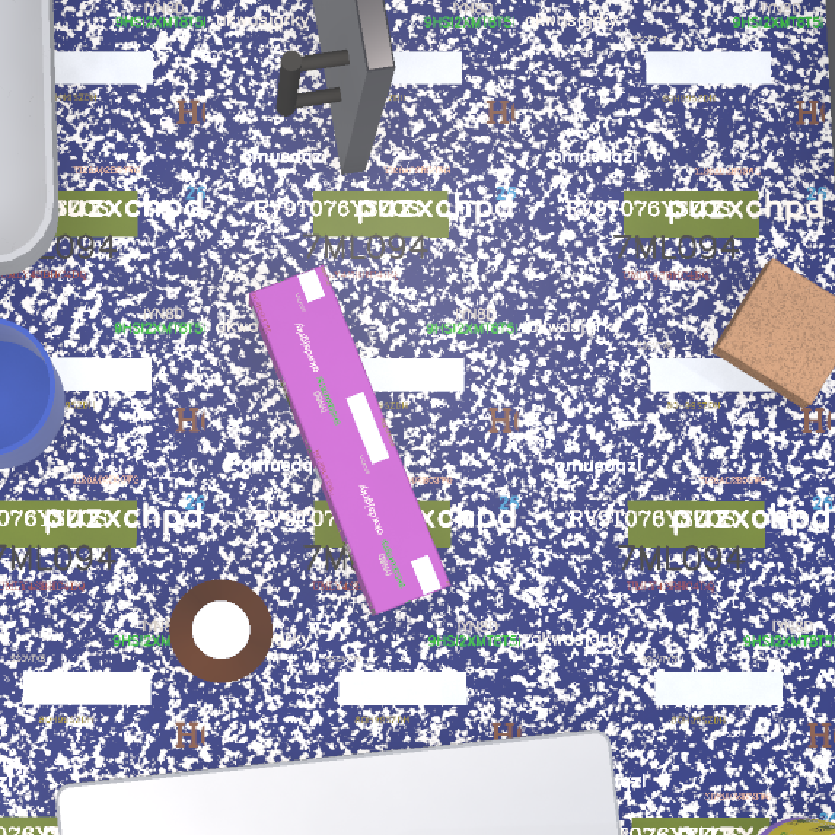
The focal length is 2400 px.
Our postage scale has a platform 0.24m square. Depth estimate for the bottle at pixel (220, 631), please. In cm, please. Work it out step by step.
Physical size ≈ 5.4 cm
Edges: (184, 667), (256, 594)
Apparent size = √((256 − 184)² + (667 − 594)²) = 103 px
Depth = focal length × physical size ÷ apparent size = 2400 × 5.4 ÷ 103 = 125.8 cm
